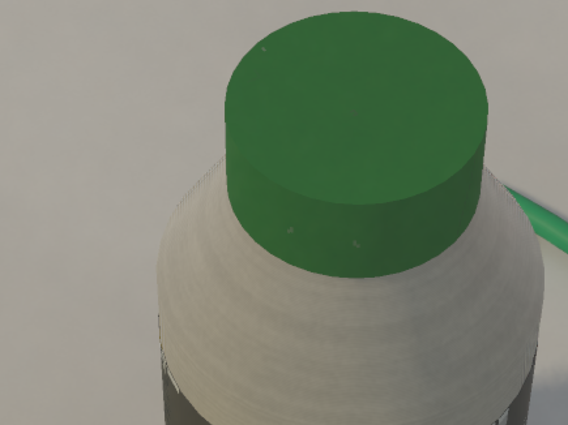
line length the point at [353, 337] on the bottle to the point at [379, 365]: 0.005 meters
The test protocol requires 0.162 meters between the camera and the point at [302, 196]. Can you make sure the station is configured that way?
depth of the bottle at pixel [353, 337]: 0.268 meters
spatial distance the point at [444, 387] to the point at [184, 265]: 0.035 meters
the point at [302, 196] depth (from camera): 0.256 meters
